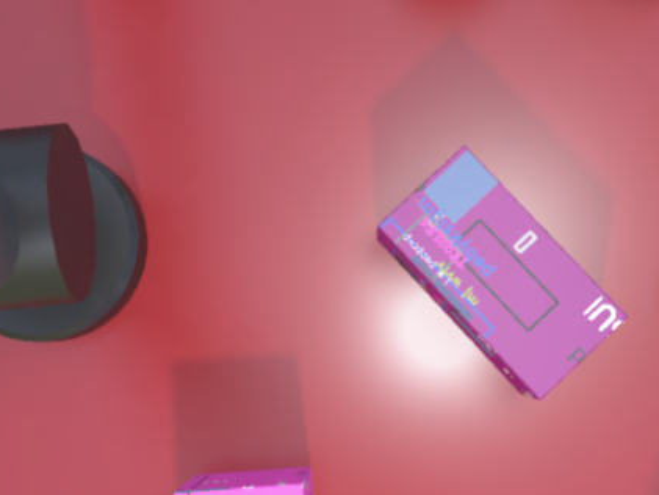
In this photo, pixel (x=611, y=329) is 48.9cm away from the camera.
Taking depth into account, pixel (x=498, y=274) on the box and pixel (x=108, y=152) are 21.3cm apart.
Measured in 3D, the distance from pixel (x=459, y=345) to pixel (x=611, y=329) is 9.1cm.
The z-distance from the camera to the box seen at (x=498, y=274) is 49.3cm.
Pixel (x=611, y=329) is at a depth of 48.9cm.
